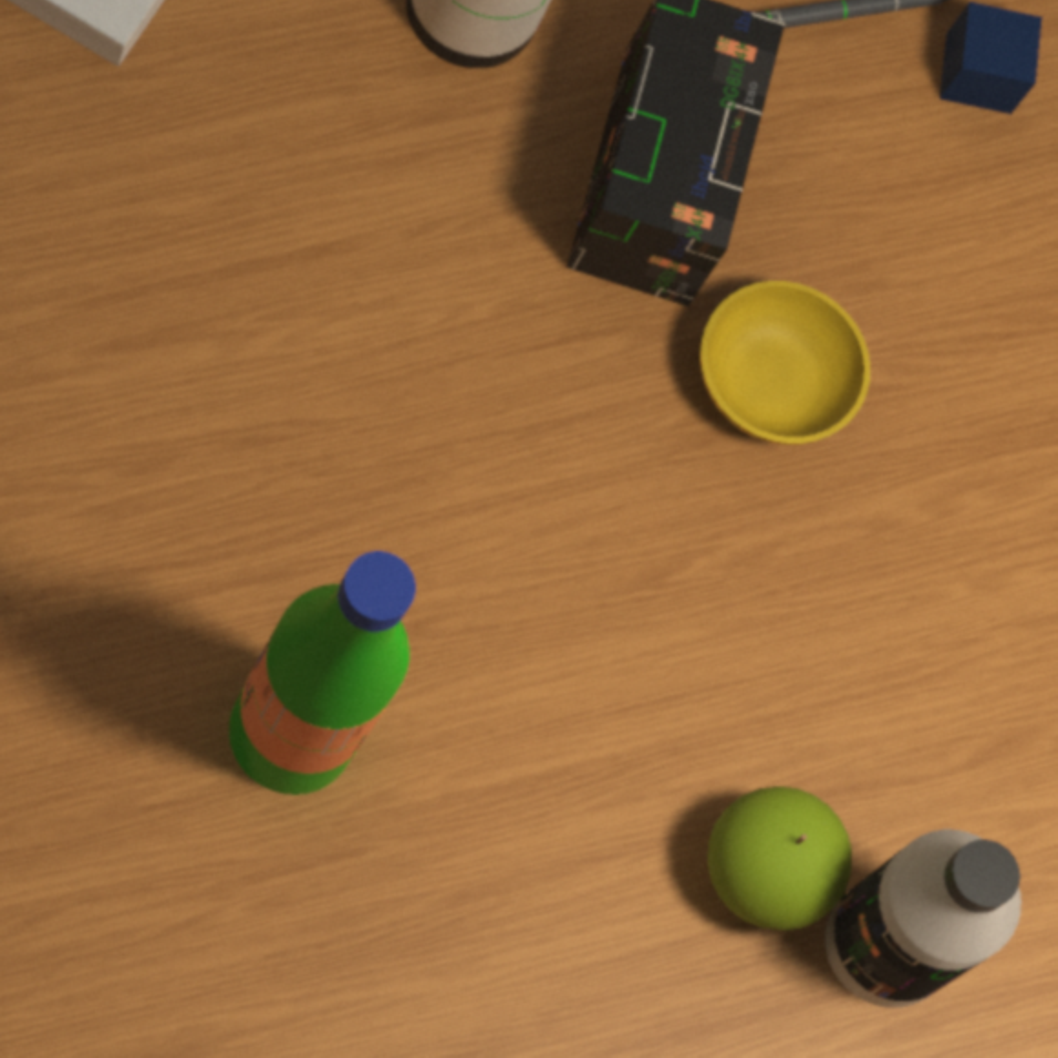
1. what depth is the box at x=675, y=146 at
about 6.2 feet
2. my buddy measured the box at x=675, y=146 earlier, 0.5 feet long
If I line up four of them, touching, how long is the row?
2 feet
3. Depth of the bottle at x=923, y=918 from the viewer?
about 6 feet
